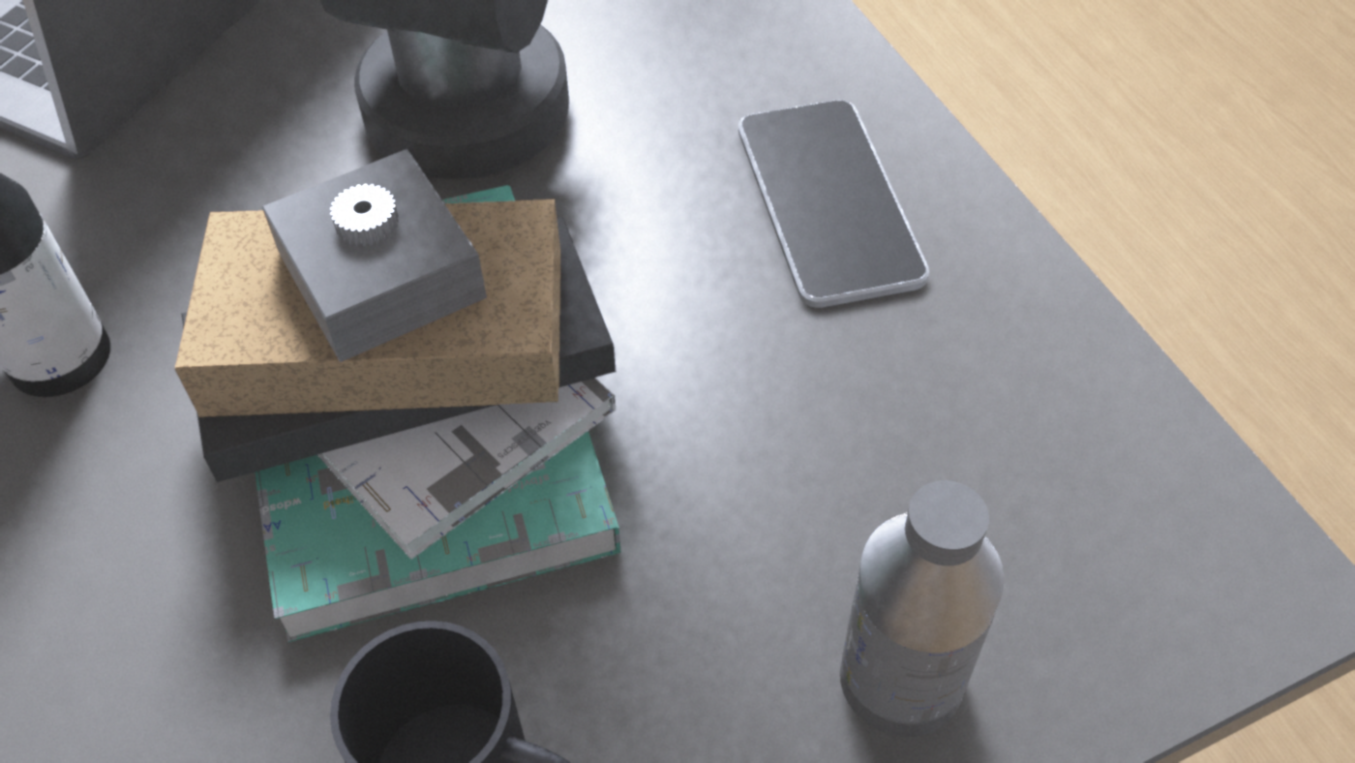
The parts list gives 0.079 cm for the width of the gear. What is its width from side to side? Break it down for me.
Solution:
0.079 cm can't be right, so I'll go by the picture.
Distance ≈ 60.6 cm
Edge pixels: (334, 223), (395, 206)
Apparent span = sqrt((395 - 334)^2 + (223 - 206)^2) = 63 px
Focal length ≈ 1350 px
Real span = distance * apparent span / focal length = 60.6 * 63 / 1350 = 2.8 cm
